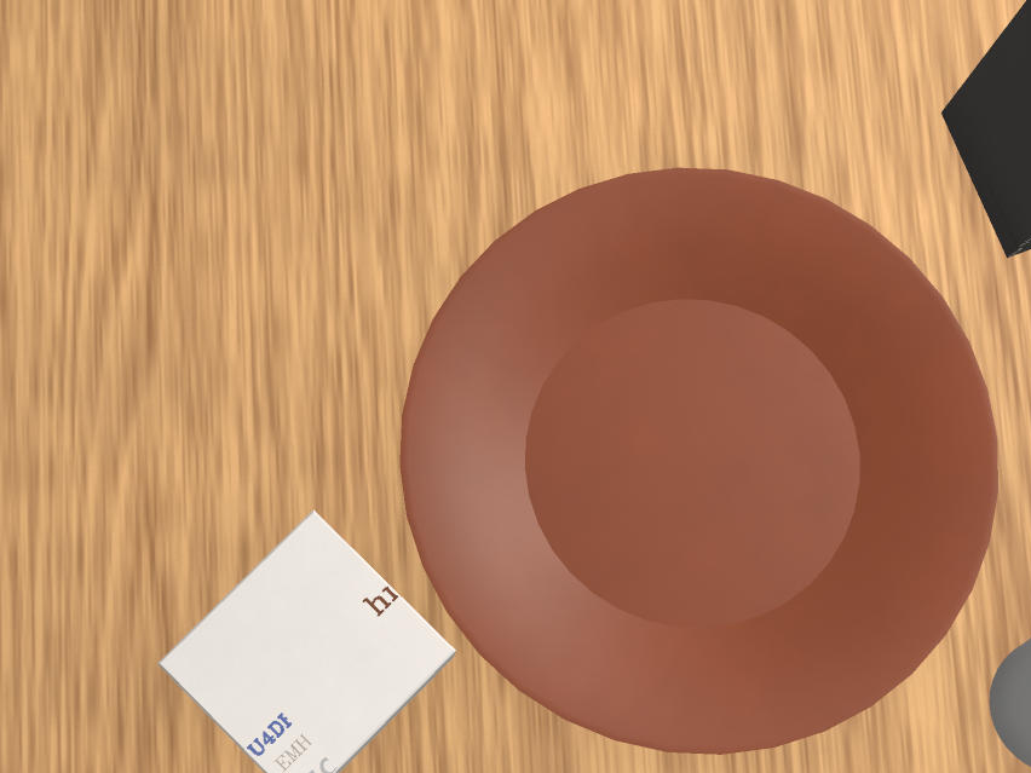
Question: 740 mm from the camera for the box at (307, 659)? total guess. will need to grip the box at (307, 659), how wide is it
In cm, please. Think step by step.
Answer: Depth ≈ 66.1 cm
Endpoints: (230, 736), (385, 581)
Size in pixels = sqrt((385 - 230)^2 + (736 - 581)^2) = 219 px
Focal length ≈ 1880 px
Actual size = depth * size in pixels / focal length = 66.1 * 219 / 1880 = 7.7 cm
